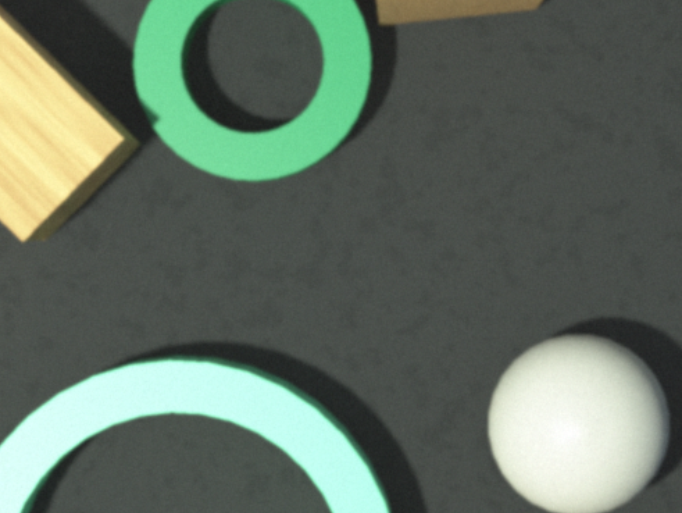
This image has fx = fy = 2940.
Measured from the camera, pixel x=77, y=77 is 671 mm away.
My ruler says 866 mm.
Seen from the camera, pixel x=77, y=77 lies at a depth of 866 mm.
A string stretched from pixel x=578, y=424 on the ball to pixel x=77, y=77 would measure 182 mm.
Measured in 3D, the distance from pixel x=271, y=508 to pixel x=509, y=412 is 85 mm.
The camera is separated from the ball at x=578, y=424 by 813 mm.
